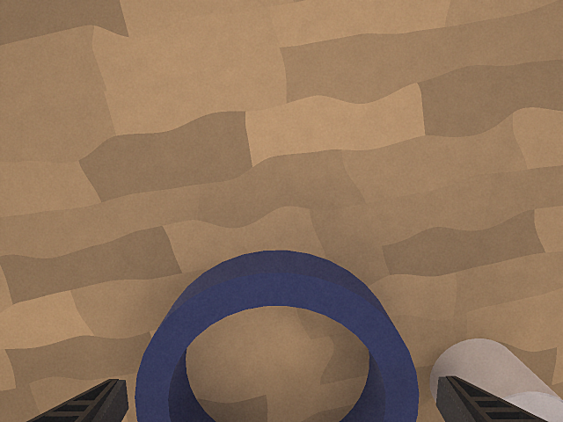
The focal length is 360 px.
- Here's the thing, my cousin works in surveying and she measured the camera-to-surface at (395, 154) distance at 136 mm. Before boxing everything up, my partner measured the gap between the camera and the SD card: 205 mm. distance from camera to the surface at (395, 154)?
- You said it's 136 mm.
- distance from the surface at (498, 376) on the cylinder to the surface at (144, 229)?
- Straight line: 139 mm.
